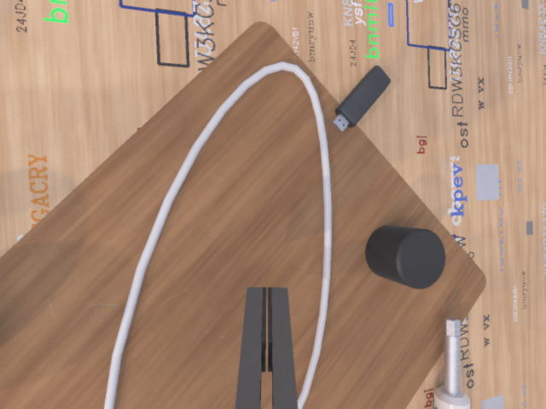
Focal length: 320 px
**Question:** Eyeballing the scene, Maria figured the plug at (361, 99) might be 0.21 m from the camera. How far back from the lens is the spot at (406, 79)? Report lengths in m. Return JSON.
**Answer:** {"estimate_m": 0.202}

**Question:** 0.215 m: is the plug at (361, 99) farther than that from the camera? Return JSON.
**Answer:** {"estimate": false}

